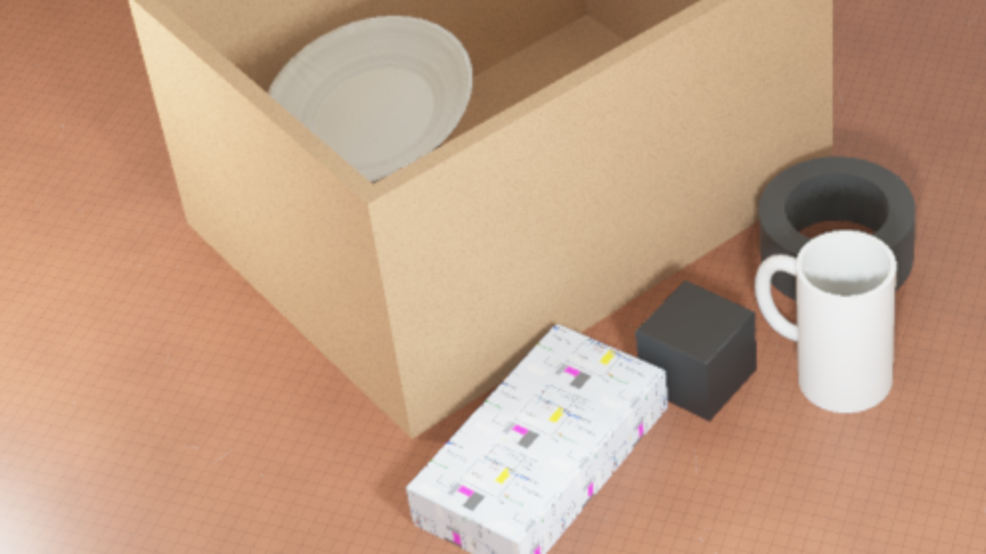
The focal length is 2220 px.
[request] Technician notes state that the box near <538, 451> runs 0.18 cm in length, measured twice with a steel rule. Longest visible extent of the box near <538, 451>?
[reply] About 0.18 meters, going by the photo. Is 0.18 cm a typo?
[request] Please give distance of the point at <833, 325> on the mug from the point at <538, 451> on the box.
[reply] 0.21 meters
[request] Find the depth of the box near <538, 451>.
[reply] 1.47 meters
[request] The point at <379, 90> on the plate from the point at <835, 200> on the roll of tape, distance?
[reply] 0.35 meters
